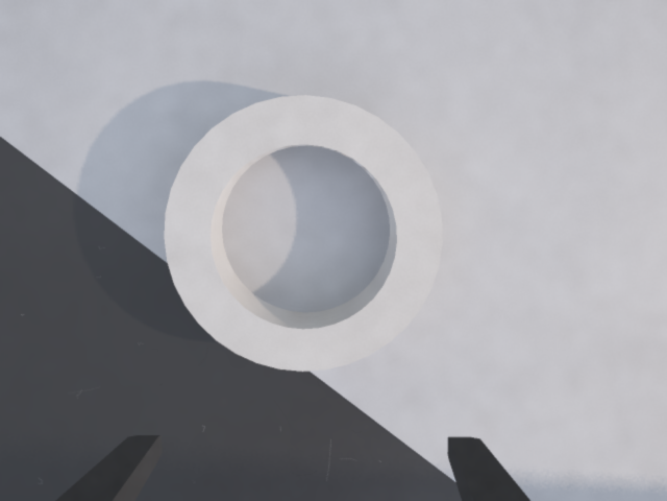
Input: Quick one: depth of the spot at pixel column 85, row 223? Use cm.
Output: 23.6 centimeters
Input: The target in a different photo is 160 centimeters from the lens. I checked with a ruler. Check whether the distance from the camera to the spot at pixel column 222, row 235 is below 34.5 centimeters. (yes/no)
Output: yes
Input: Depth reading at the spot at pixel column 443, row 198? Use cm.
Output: 23.6 centimeters
